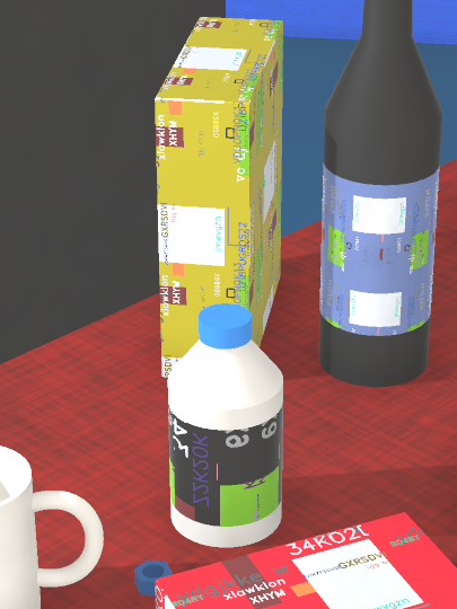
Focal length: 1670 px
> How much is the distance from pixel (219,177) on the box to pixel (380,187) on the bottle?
103mm
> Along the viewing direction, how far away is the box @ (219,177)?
1069mm
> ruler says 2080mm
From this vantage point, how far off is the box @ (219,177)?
2080mm
